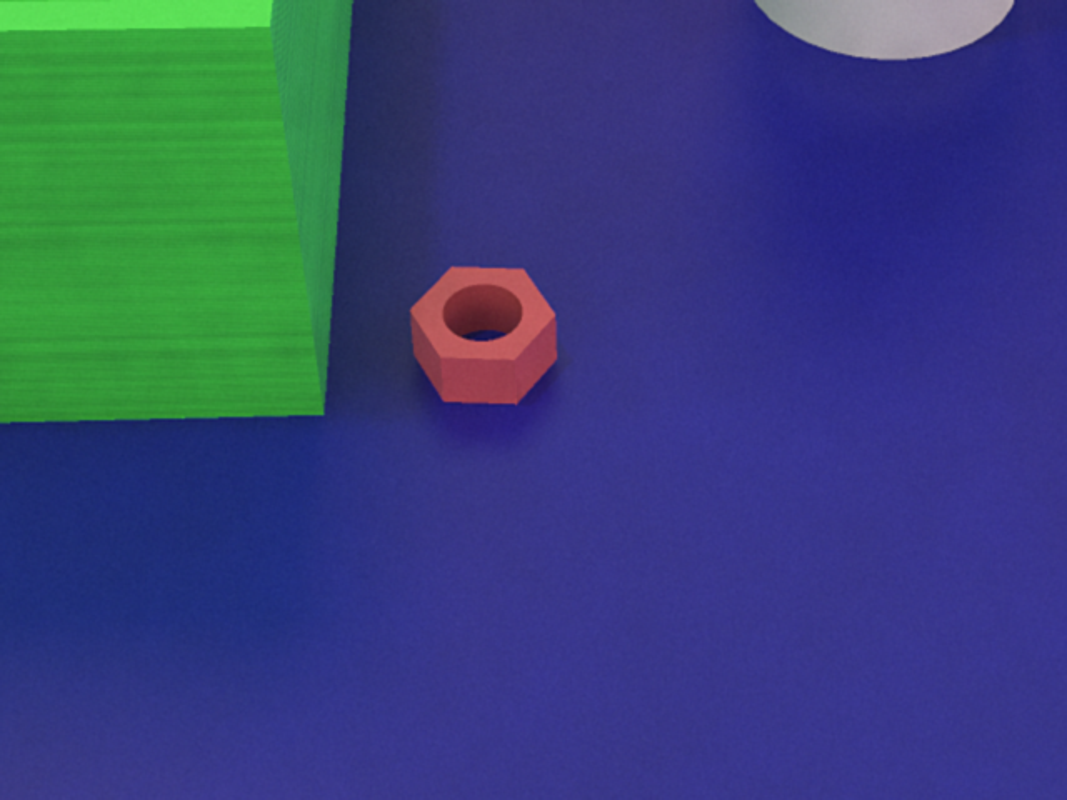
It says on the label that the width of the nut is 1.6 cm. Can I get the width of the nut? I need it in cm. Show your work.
Physical size = 1.6 cm (your figure)
No estimate is needed, so the answer is 1.6 cm.
